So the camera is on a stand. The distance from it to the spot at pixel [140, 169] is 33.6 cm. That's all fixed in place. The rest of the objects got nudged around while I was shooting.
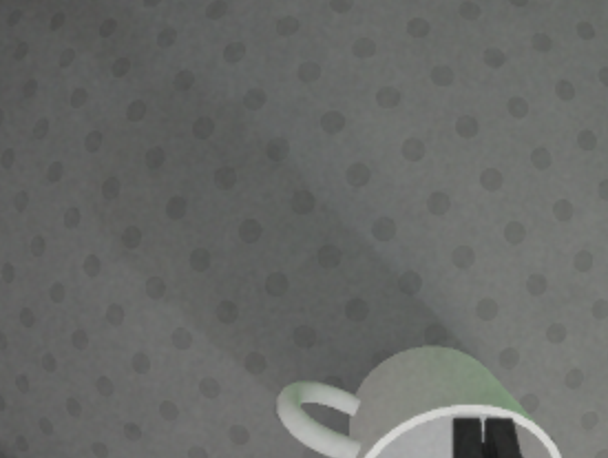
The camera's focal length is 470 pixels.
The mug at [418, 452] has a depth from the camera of 30.4 cm.
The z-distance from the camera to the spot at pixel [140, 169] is 33.6 cm.
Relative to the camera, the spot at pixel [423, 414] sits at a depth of 19.7 cm.
